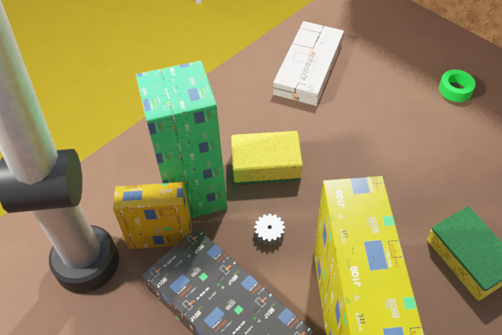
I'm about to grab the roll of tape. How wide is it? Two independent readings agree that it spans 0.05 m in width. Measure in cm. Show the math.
Physical span = 5.0 cm (from the question)
So the width is 5.0 cm.
